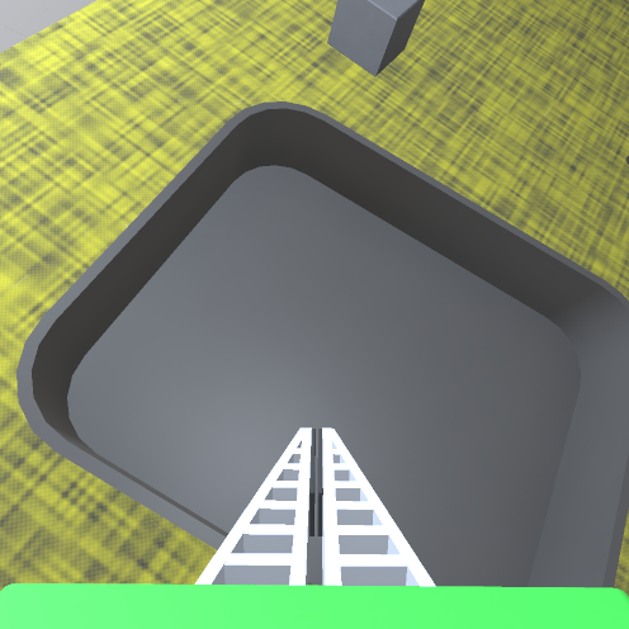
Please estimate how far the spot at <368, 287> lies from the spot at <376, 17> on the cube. About 0.219 m
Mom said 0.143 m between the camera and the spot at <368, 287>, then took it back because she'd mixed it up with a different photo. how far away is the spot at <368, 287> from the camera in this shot About 0.306 m
